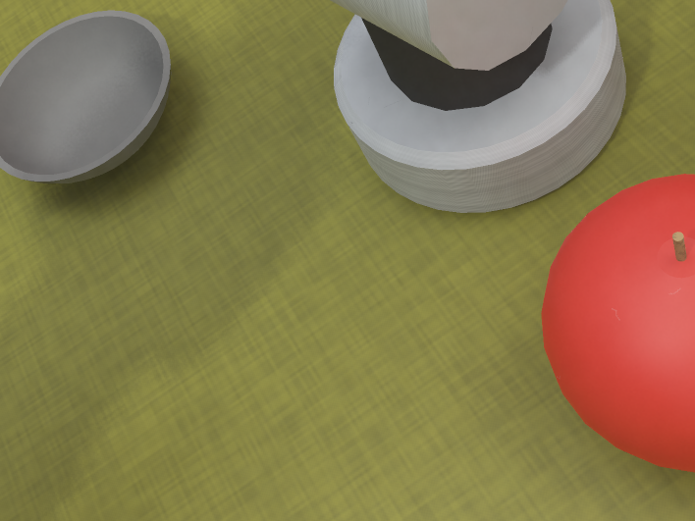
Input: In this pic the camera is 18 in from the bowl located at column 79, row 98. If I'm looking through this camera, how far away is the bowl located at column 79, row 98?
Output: 18 in
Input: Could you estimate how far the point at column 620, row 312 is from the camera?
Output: 10.7 in
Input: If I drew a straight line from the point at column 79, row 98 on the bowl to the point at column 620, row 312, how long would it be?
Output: 10.5 in
